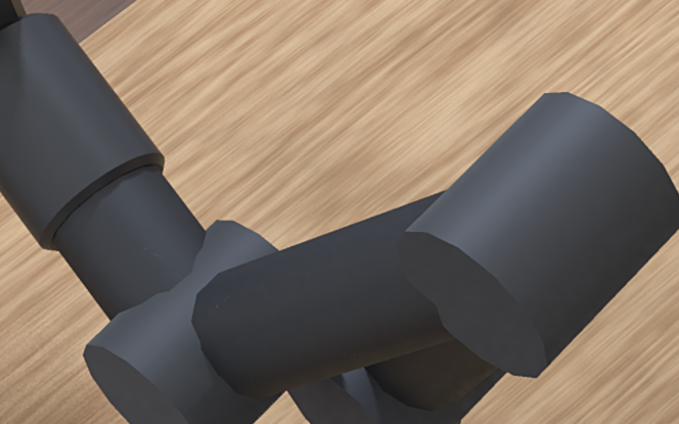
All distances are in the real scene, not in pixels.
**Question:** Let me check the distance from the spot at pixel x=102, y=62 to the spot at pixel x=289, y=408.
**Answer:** 212 millimetres or so.

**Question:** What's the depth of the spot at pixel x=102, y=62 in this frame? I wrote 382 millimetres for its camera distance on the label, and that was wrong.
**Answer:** Roughly 1458 millimetres from the viewpoint.

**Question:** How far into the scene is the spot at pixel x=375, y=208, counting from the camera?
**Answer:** Roughly 1420 millimetres from the viewpoint.

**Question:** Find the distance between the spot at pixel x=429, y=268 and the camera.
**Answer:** Somewhere near 988 millimetres.

